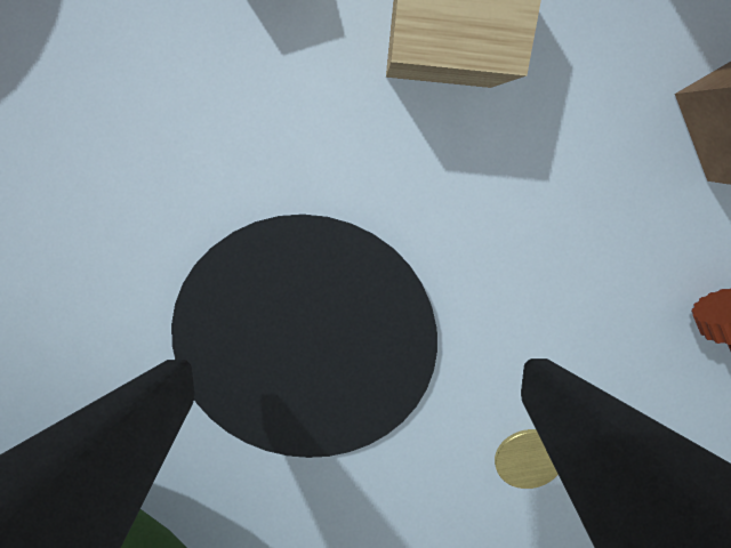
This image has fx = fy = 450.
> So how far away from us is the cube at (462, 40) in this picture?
9.7 cm
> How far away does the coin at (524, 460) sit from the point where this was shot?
16.5 cm
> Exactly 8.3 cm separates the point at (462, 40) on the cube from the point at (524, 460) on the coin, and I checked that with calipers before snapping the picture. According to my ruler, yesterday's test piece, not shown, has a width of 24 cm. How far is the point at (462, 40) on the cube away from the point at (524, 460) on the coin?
8.3 cm
